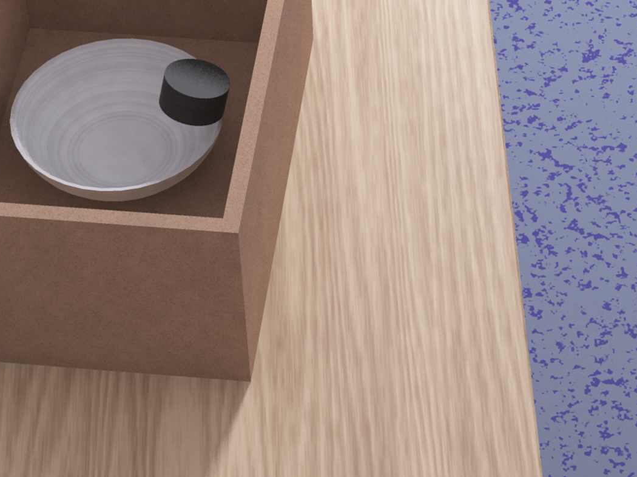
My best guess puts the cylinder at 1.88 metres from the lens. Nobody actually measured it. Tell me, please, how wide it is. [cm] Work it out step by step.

Depth ≈ 191.1 cm
Edges: (162, 85), (226, 99)
Apparent span = √((226 − 162)² + (99 − 85)²) = 66 px
Focal length ≈ 2390 px
Physical span = depth × apparent span / focal length = 191.1 × 66 / 2390 = 5.3 cm
